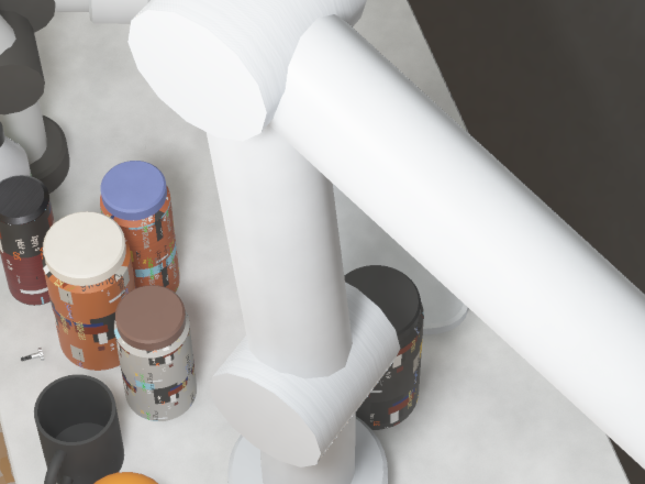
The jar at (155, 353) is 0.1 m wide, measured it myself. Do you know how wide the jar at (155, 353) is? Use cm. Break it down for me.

Actual size ≈ 10.0 cm (as stated)
So the width is 10.0 cm.
